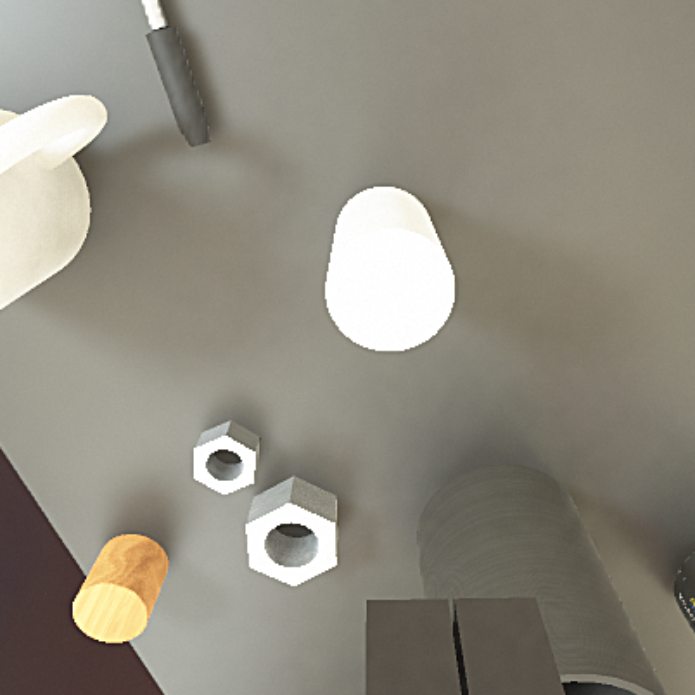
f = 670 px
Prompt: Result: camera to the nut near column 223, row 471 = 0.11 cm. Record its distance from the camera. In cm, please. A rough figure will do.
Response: About 31 cm, going by the photo. Is 0.11 cm a typo?

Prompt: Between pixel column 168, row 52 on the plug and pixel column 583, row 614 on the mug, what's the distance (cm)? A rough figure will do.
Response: That's roughly 24 cm.

